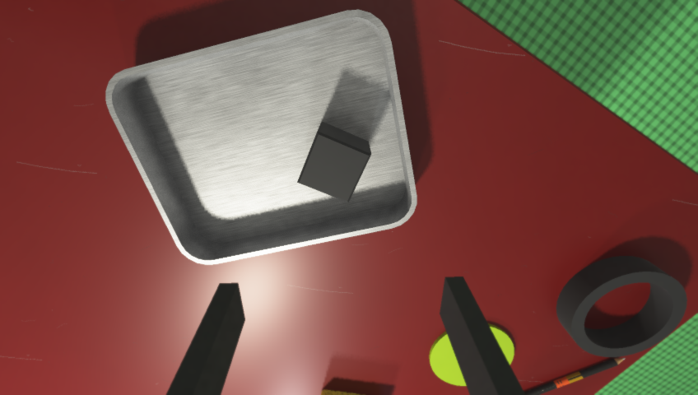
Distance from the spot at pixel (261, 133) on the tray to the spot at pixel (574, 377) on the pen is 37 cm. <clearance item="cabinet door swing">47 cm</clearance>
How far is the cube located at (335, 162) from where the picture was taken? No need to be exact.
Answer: roughly 20 cm
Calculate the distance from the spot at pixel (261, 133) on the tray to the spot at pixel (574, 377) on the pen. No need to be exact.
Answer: 37 cm
